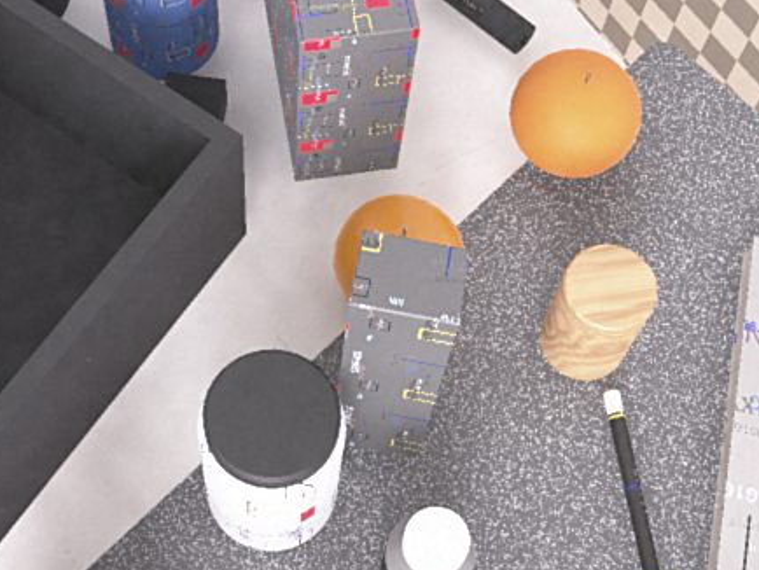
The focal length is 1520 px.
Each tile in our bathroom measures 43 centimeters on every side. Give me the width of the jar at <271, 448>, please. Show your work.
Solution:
Depth ≈ 69.6 cm
Edge pixels: (201, 450), (341, 450)
Span in the image = 341 − 201 = 140 px
True span = depth × span in the image / focal length = 69.6 × 140 / 1520 = 6.4 cm
